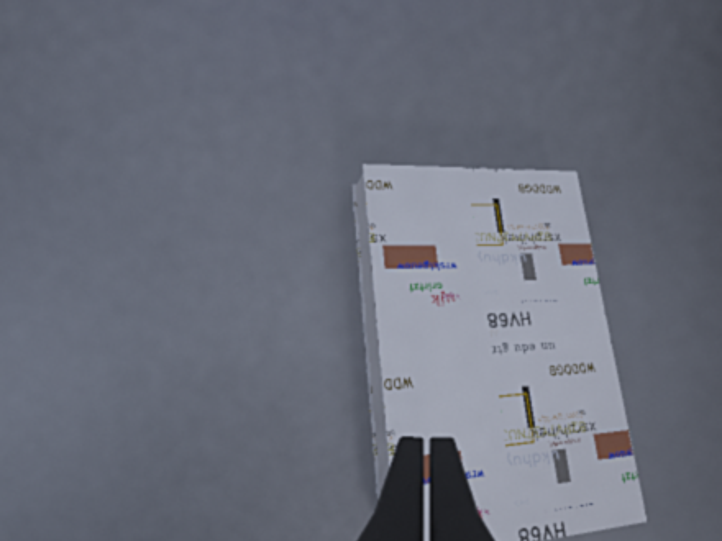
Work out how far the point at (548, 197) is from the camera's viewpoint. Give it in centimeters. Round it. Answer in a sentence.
That's 34 cm.
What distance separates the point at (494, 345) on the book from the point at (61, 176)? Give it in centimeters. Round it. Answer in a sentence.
The distance is about 23 cm.
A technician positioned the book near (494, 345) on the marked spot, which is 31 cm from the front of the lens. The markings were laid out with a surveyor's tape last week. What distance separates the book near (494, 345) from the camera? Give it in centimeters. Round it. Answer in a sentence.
It's 31 cm away.
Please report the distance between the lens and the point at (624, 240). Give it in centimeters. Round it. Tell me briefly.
38 cm from the camera.
